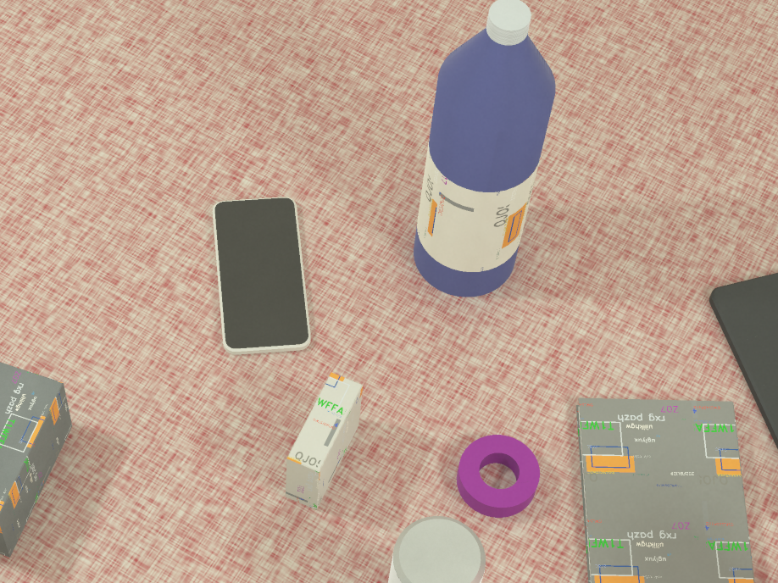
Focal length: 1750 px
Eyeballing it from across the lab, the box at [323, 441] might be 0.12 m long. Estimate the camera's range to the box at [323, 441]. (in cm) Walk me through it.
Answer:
Physical size ≈ 10.5 cm
Endpoints: (294, 499), (352, 381)
Size in the image = √((352 − 294)² + (499 − 381)²) = 131 px
Depth = focal length × physical size / size in the image = 1750 × 10.5 / 131 = 140.3 cm
